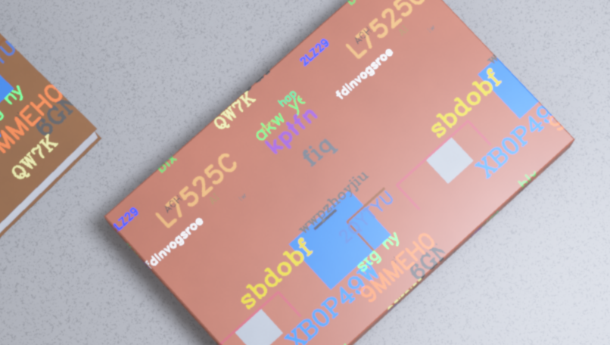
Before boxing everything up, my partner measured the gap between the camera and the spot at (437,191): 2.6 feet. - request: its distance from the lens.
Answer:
2.6 feet.
